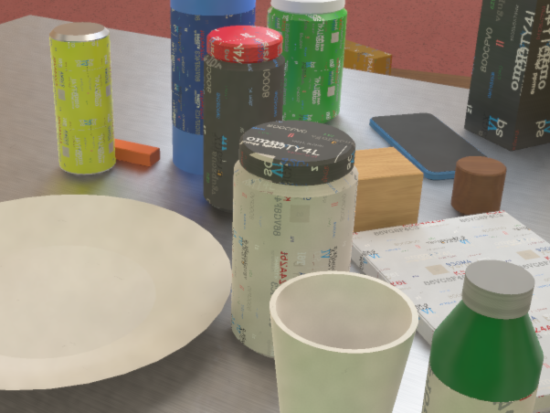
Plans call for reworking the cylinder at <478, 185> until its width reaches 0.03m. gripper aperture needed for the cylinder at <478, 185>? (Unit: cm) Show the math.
Distance ≈ 70.7 cm
Edges: (453, 182), (503, 190)
Apparent size = √((503 − 453)² + (190 − 182)²) = 51 px
Focal length ≈ 850 px
True size = distance × apparent size / focal length = 70.7 × 51 / 850 = 4.2 cm
